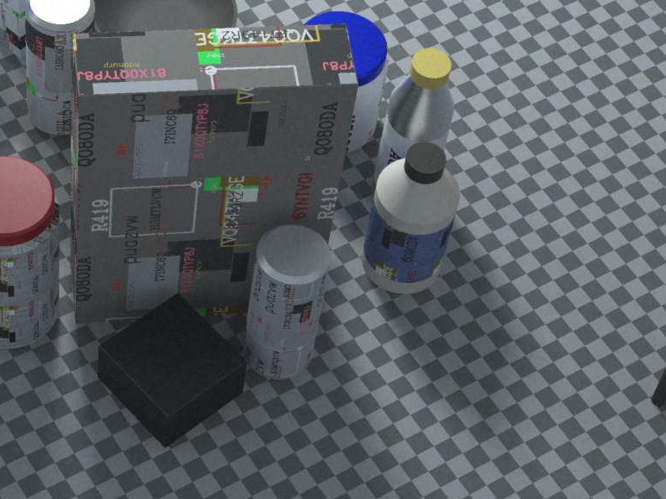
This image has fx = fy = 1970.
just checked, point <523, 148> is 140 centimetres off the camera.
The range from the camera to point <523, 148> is 140 centimetres.
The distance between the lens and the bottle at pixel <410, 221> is 125 centimetres.
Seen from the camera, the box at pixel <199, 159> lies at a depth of 115 centimetres.
